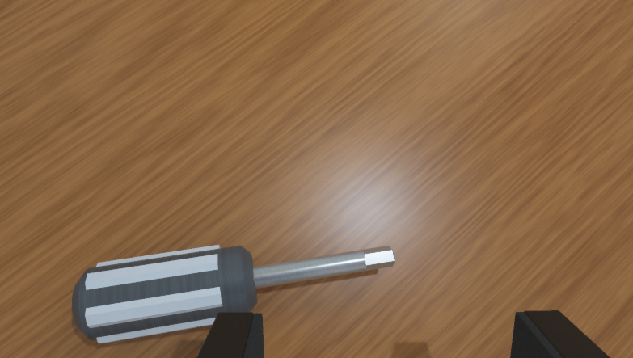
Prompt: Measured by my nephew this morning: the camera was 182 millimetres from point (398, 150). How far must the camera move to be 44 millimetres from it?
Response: 138 millimetres

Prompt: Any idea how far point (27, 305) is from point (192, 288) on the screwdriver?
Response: 66 millimetres

